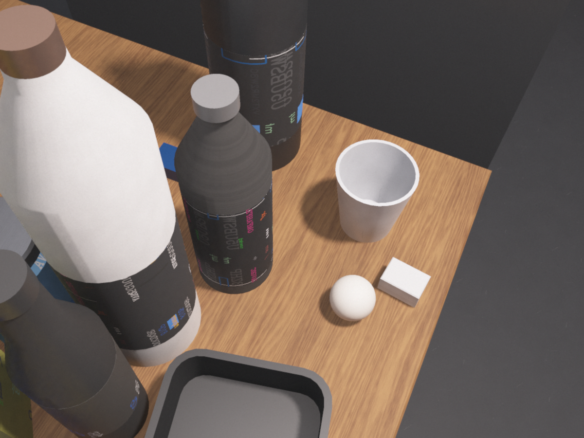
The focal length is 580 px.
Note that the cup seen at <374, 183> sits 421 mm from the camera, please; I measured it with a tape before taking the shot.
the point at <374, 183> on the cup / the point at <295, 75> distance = 97 mm
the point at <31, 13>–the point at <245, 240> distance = 178 mm
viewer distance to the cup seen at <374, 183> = 421 mm
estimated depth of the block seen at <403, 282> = 384 mm
